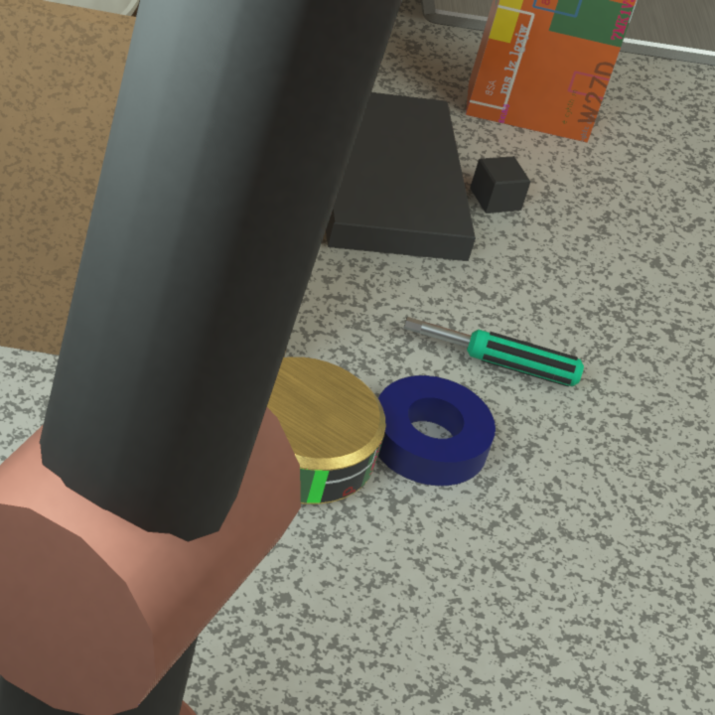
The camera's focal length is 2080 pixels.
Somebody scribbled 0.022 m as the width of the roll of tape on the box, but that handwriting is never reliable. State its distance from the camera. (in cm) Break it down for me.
True size ~ 6.3 cm
Edge pixels: (384, 430), (495, 430)
Size in the image = 495 - 384 = 111 px
Distance from the camera = focal length * true size / size in the image = 2080 * 6.3 / 111 = 118.1 cm
